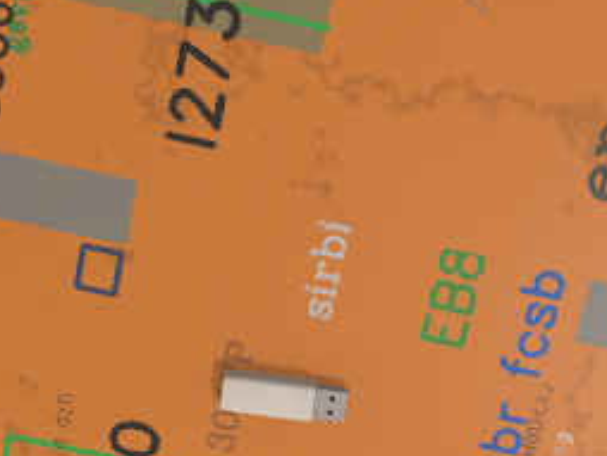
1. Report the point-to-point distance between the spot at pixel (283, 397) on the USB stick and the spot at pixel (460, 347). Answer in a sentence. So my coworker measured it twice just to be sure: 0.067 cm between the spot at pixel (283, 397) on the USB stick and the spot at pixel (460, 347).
It looks closer to 0.067 m, so I'd double-check that 0.067 cm.
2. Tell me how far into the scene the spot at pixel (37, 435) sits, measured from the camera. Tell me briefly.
Estimated at 0.391 m.
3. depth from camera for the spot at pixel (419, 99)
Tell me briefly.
Maybe 0.349 m.
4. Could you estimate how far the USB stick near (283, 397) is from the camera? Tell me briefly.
0.37 m or so.
